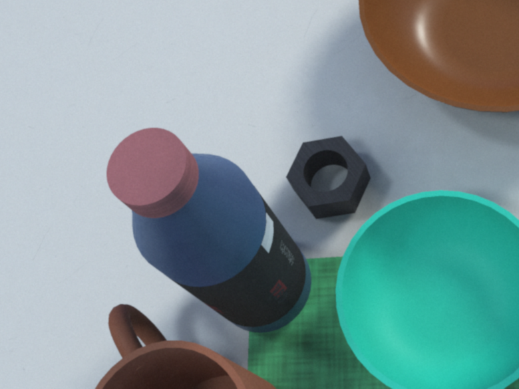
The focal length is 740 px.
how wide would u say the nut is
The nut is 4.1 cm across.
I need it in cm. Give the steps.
True size = 4.1 cm, as given
So the width is 4.1 cm.
